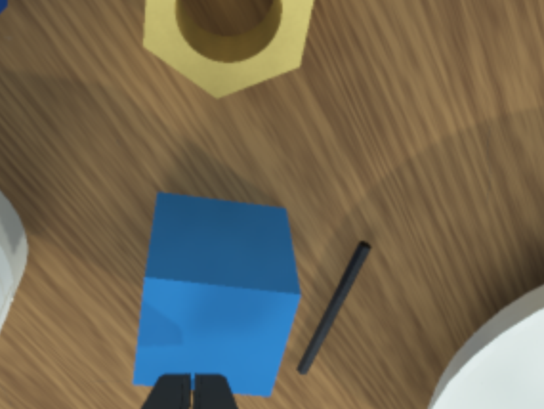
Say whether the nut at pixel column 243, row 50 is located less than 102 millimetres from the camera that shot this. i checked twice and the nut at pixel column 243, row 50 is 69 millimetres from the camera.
Yes

